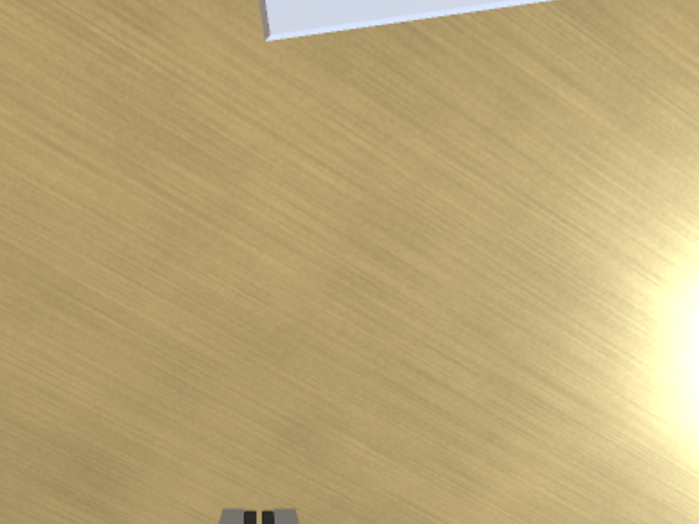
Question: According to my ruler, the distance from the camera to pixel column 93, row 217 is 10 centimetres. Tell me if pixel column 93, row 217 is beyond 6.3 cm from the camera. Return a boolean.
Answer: True

